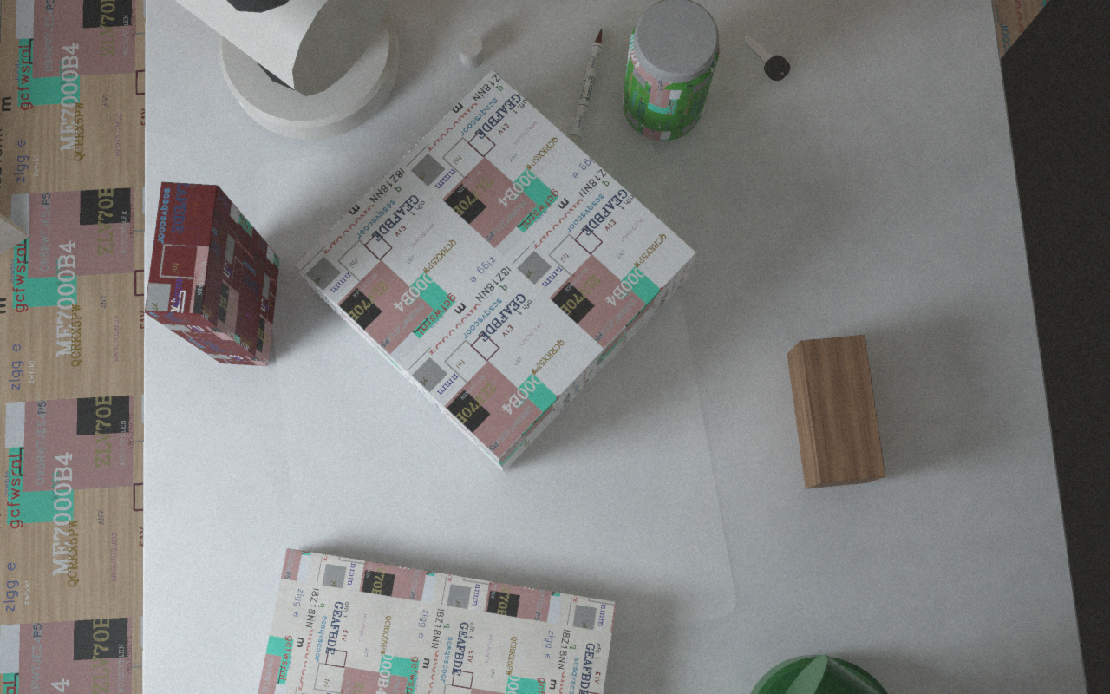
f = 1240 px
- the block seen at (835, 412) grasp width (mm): 59
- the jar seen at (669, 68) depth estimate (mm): 867
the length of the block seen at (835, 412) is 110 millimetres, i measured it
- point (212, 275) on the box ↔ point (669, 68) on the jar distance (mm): 355
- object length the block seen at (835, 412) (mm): 110
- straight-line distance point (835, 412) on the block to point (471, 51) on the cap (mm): 414
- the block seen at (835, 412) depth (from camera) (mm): 926
